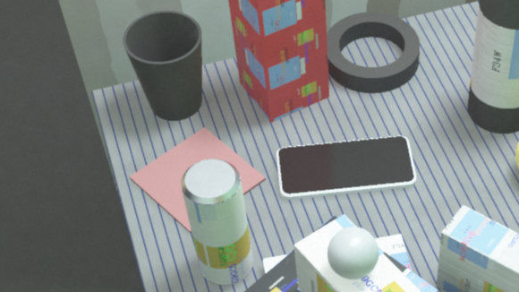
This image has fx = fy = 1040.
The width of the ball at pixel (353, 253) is 4 cm.
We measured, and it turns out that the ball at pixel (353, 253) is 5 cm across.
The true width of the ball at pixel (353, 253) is 5 cm.
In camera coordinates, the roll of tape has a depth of 137 cm.
